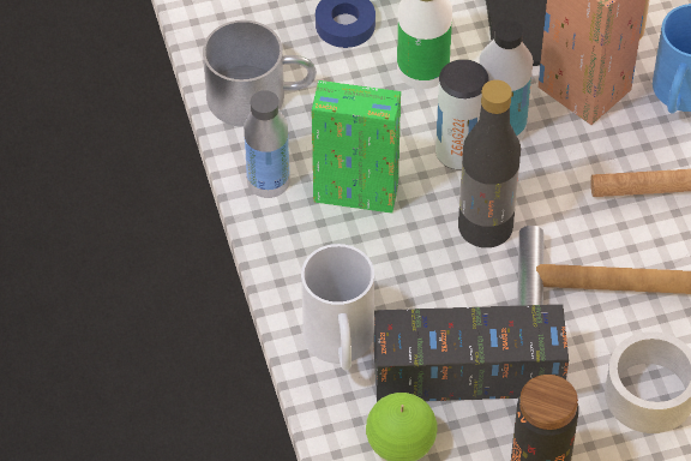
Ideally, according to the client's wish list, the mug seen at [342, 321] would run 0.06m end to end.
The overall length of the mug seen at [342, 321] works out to 0.13m.
